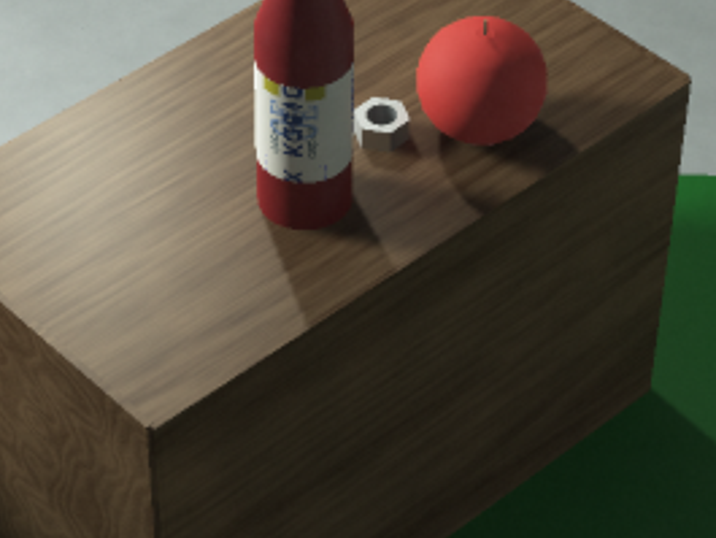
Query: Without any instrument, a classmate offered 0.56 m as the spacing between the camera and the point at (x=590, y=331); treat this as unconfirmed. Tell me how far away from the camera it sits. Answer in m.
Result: 1.77 m.
